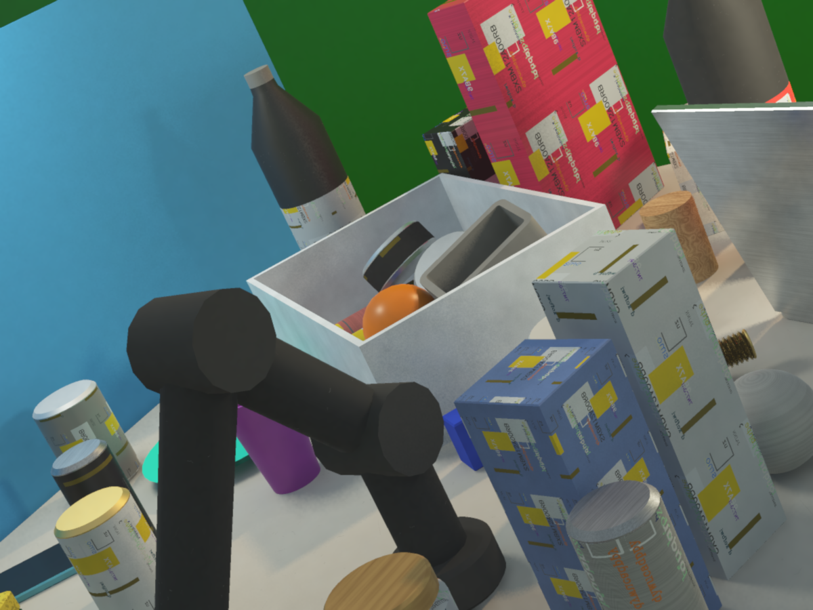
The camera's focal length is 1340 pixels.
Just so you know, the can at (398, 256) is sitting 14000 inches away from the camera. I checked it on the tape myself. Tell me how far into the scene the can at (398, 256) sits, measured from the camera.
Roughly 55.5 inches. The 14000 inches figure must have the wrong number or unit.
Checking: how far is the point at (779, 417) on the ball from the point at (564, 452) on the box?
8.7 inches.
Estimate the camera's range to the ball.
34.8 inches.
